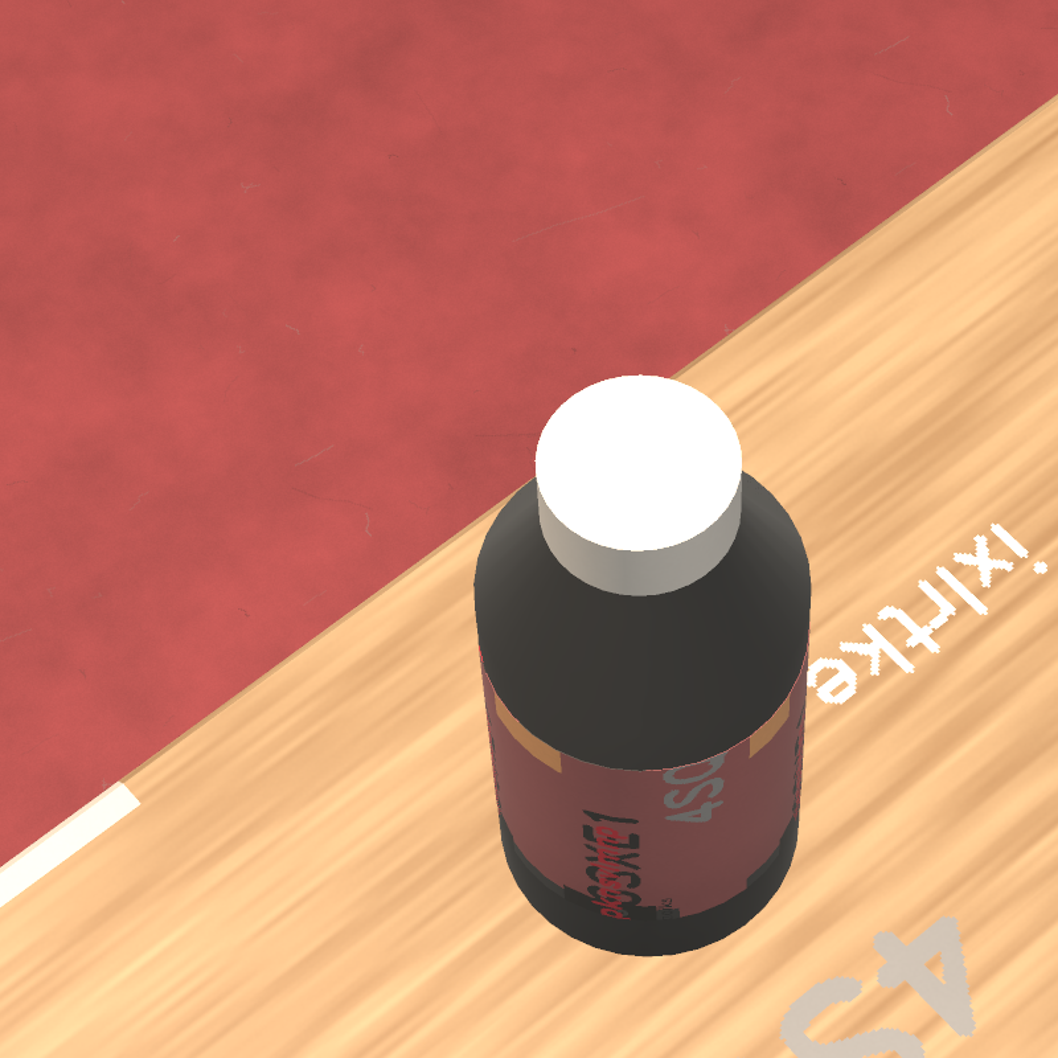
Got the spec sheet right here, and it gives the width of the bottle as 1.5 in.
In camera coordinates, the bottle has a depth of 15.4 in.
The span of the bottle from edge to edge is 1.5 in.
